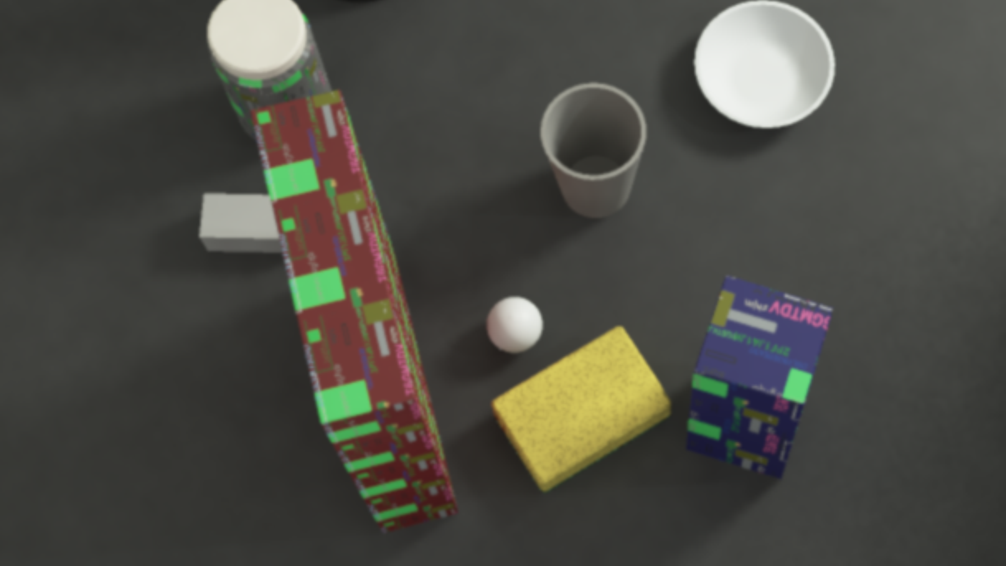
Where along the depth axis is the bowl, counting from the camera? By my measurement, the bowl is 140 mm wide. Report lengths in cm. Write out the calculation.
True span = 14.0 cm (your figure)
Edge pixels: (696, 64), (833, 64)
Apparent span = 833 - 696 = 137 px
Focal length ≈ 1960 px
Depth = focal length * true span / apparent span = 1960 * 14.0 / 137 = 200.3 cm
